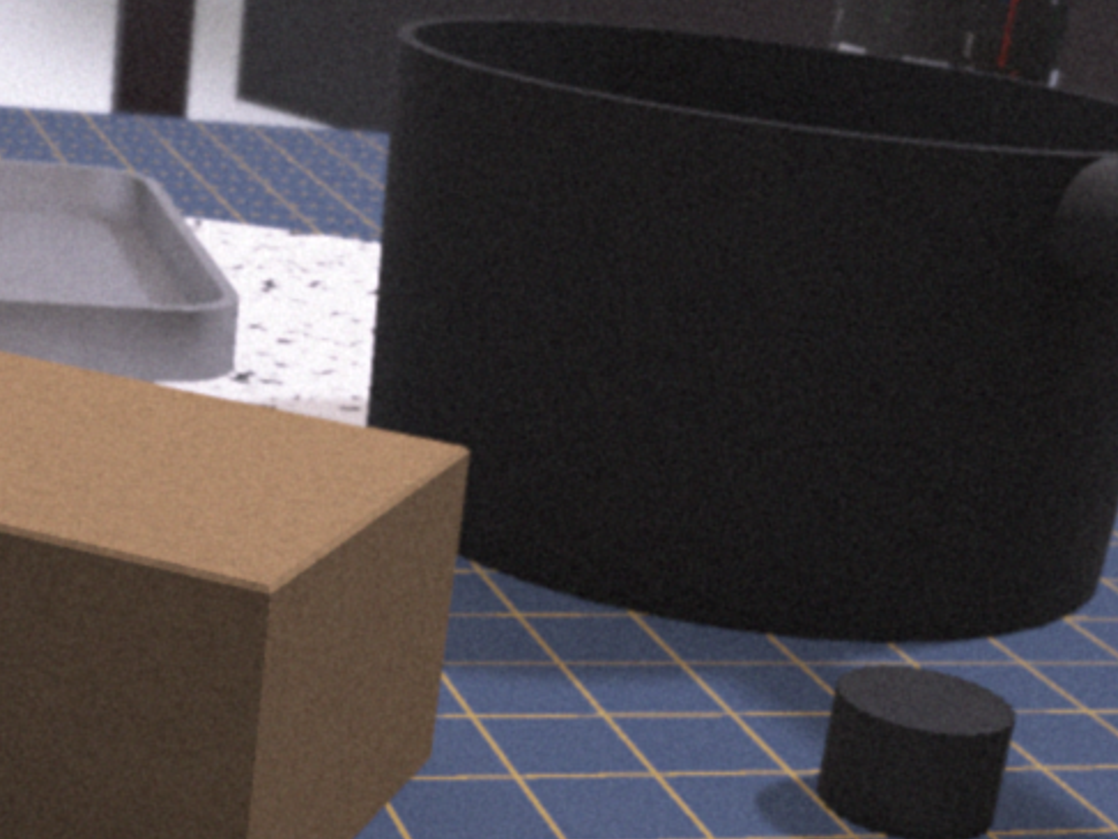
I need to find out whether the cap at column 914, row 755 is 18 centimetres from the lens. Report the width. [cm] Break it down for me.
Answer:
Distance from the camera ≈ 35.1 cm
Endpoints: (826, 736), (1001, 772)
Span in the image = sqrt((1001 - 826)^2 + (772 - 736)^2) = 179 px
Focal length ≈ 2260 px
Actual span = distance from the camera * span in the image / focal length = 35.1 * 179 / 2260 = 2.8 cm
